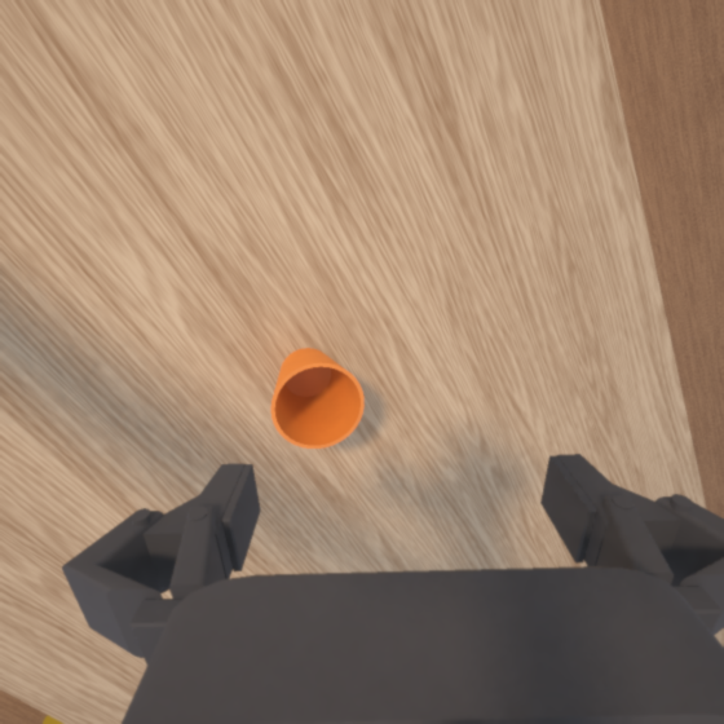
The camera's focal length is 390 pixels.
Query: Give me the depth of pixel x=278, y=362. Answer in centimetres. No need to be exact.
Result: 37 cm
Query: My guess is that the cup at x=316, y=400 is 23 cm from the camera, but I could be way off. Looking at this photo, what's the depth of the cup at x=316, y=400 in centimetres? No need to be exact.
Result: 37 cm
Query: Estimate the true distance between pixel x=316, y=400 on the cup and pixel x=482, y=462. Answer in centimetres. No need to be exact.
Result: 23 cm
